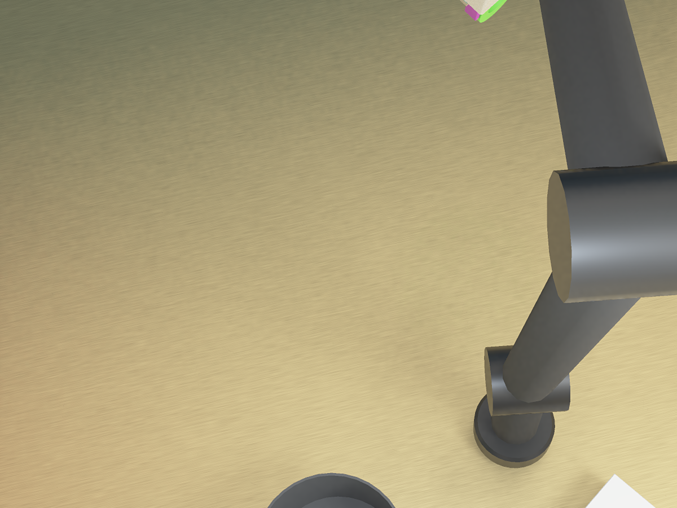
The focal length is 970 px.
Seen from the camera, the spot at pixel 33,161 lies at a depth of 1.43 m.
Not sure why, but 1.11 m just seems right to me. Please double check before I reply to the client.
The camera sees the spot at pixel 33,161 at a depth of 1.43 m.
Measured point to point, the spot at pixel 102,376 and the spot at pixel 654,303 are 0.723 m apart.
